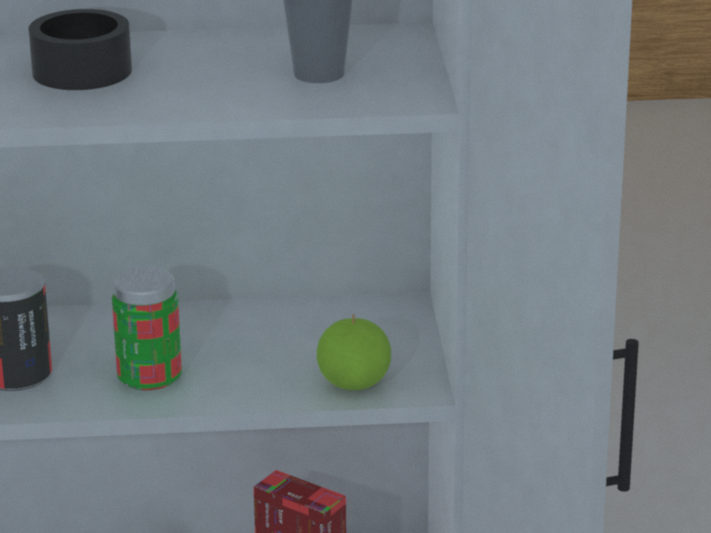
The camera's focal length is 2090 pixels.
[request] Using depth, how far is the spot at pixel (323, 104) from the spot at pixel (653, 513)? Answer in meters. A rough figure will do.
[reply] ~0.8 m
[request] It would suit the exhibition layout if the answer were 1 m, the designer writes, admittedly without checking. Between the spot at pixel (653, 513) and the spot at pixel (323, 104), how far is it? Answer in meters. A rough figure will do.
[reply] ~0.8 m
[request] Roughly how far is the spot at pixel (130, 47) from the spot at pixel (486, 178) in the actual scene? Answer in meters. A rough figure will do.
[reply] ~0.4 m
